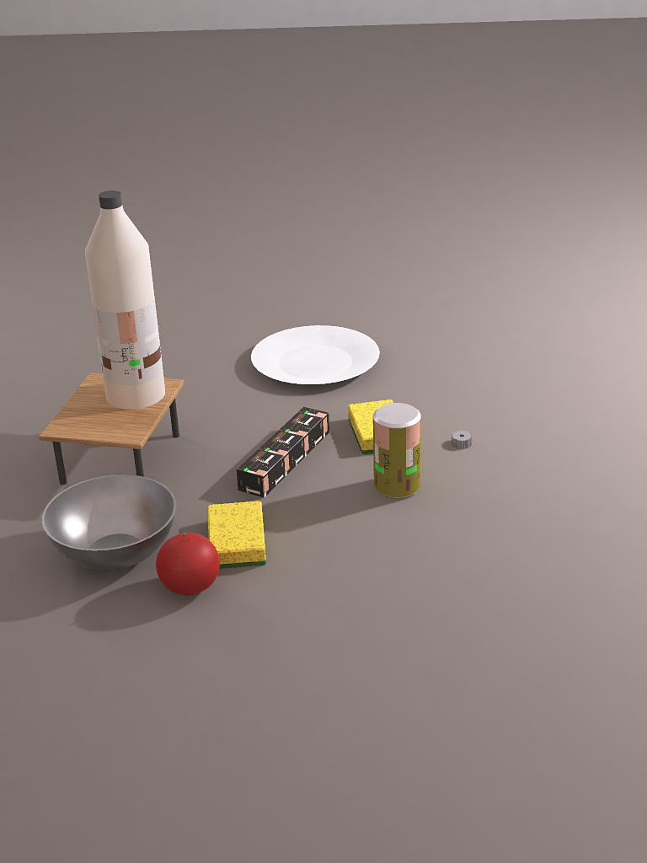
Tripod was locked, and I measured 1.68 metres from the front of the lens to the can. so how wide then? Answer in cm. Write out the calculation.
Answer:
Depth: about 168.0 cm (given)
Opposite edges: (373, 450), (419, 450)
Apparent size = 419 - 373 = 46 px
Focal length: about 1220 px
Actual size = depth * apparent size / focal length = 168.0 * 46 / 1220 = 6.3 cm
